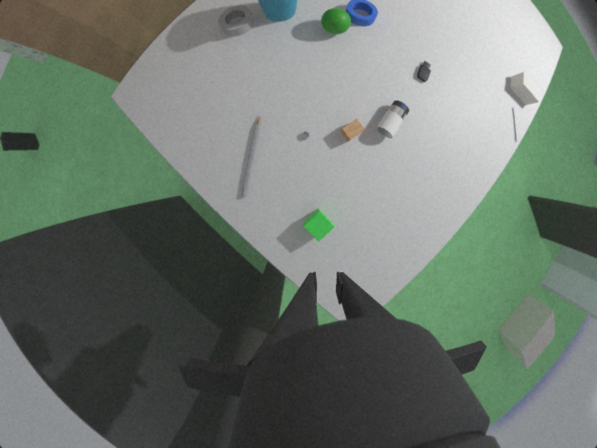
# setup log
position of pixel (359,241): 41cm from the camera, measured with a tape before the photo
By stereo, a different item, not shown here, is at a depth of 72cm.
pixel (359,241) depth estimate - 41cm
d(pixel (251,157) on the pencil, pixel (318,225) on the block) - 16cm
